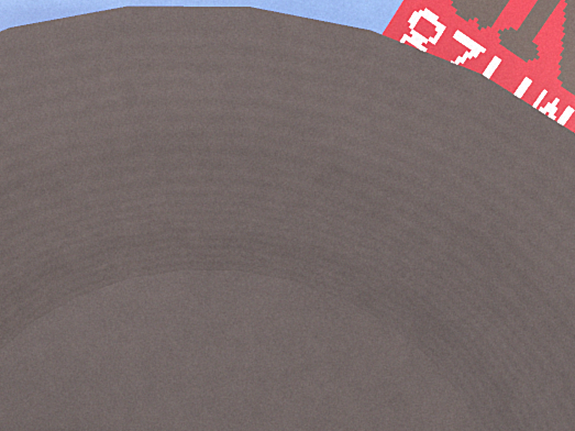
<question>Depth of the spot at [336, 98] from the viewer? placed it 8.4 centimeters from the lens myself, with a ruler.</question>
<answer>8.4 centimeters</answer>
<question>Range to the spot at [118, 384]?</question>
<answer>10.6 centimeters</answer>
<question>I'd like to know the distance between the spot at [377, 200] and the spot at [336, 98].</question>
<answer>2 centimeters</answer>
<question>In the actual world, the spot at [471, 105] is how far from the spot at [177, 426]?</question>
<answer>8.7 centimeters</answer>
